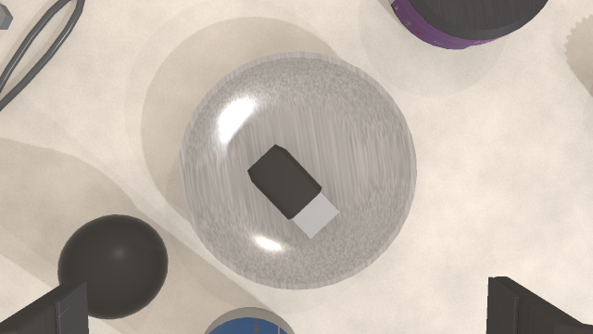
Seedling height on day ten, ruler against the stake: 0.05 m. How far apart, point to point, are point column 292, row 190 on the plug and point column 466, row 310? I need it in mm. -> 133 millimeters
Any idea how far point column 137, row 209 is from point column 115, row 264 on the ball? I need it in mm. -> 54 millimeters
